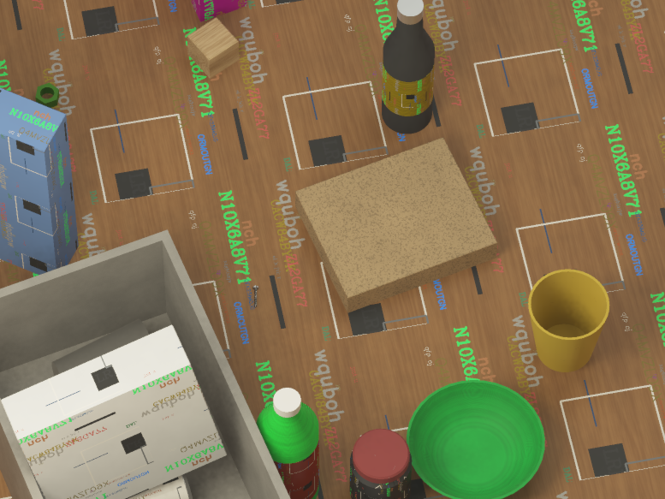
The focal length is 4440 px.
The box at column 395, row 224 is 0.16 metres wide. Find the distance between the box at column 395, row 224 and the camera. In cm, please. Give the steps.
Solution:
Physical size: about 16.0 cm (given)
Opposite edges: (318, 253), (472, 196)
Size in the image = sqrt((472 - 318)^2 + (253 - 196)^2) = 164 px
Depth = focal length * physical size / size in the image = 4440 * 16.0 / 164 = 433.2 cm
